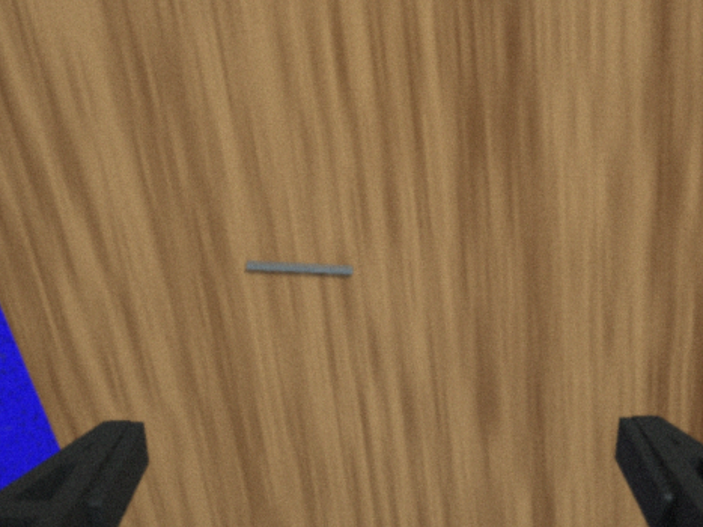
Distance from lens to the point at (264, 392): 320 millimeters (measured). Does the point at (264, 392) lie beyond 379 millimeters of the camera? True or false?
False.
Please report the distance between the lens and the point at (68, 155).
284 millimeters.
